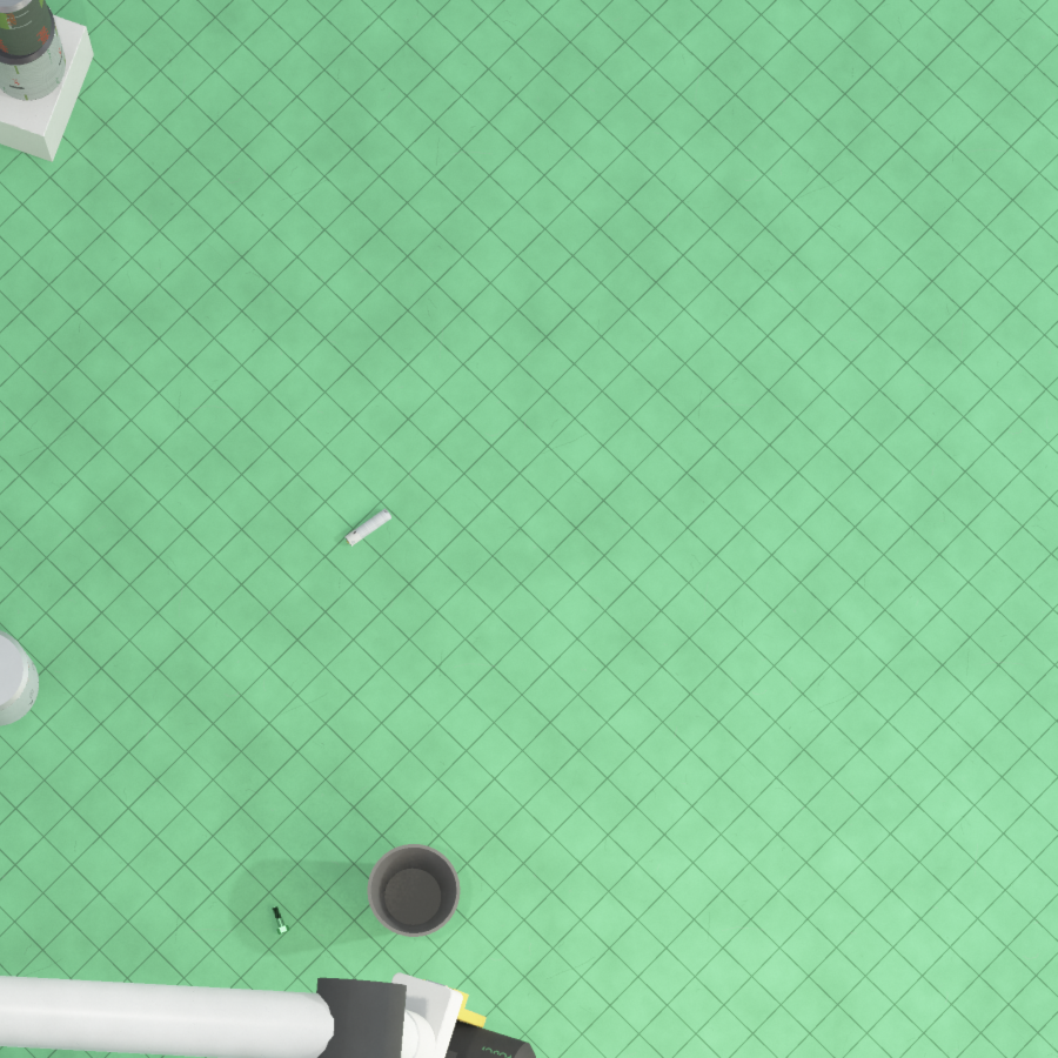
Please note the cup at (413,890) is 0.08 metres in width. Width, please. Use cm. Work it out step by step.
Physical span ≈ 8.0 cm, as given
So the width is 8.0 cm.
